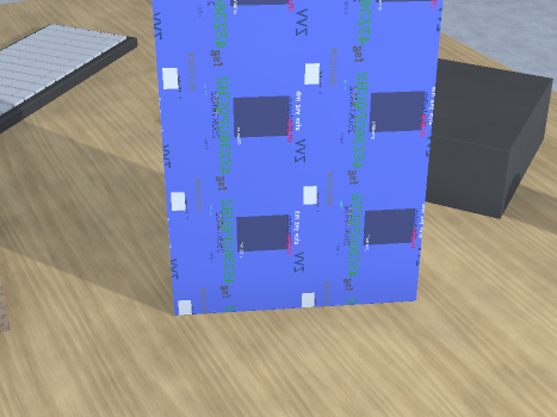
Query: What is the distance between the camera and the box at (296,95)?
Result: 61 cm
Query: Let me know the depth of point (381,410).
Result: 60.6 cm
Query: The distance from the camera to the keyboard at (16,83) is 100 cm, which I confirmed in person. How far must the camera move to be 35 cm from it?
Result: 65 cm
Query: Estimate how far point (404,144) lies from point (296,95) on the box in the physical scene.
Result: 8.4 cm
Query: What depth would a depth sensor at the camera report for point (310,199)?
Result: 63.5 cm
